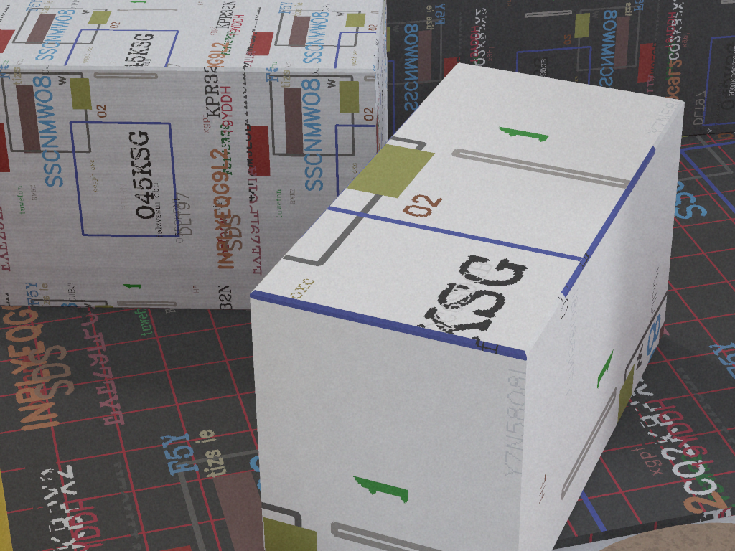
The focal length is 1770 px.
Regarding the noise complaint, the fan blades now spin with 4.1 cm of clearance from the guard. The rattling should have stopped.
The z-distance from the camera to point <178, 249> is 48.7 cm.
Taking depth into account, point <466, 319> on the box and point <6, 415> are 15.1 cm apart.
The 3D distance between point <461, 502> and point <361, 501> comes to 2.4 cm.
